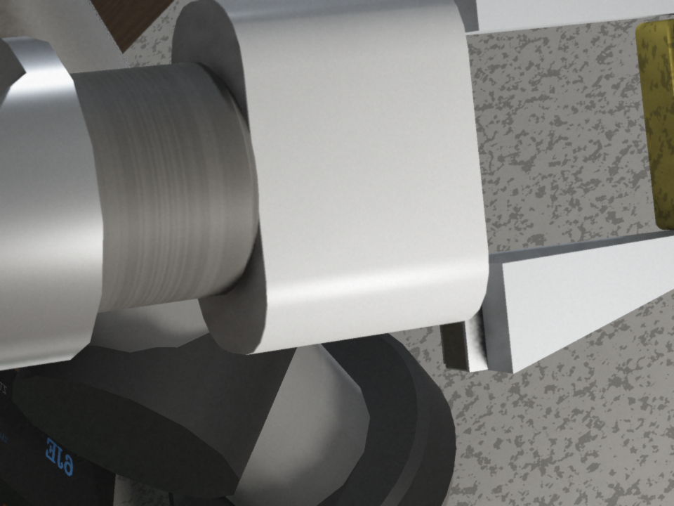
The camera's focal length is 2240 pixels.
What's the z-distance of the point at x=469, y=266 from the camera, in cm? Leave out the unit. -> 54
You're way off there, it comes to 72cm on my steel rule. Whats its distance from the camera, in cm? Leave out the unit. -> 72
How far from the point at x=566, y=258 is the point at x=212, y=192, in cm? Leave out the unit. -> 13.6
